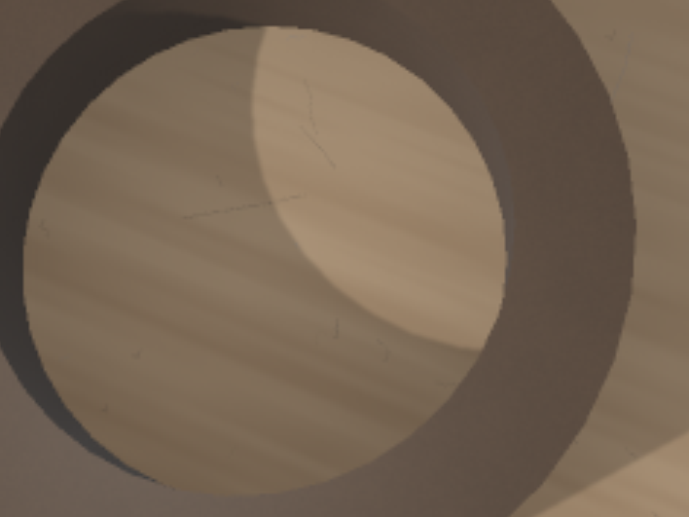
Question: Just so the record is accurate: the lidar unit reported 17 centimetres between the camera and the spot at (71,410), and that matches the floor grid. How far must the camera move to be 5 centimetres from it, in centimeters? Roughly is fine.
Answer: That comes to 12 centimetres.

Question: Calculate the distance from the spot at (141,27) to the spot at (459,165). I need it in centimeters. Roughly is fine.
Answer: It comes to 4 centimetres.

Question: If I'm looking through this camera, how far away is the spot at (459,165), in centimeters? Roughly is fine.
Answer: That's 17 centimetres.

